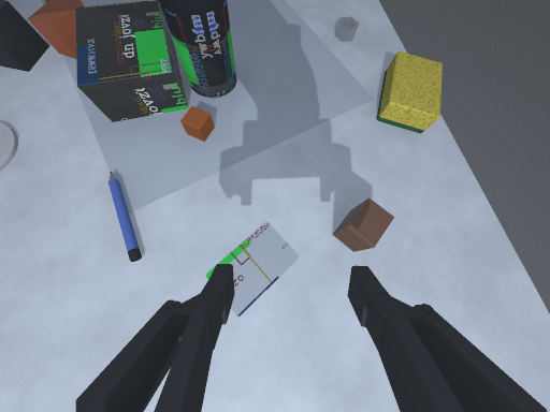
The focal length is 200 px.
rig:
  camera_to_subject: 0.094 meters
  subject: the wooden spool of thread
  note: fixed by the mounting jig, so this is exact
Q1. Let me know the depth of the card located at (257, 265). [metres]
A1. 0.214 meters

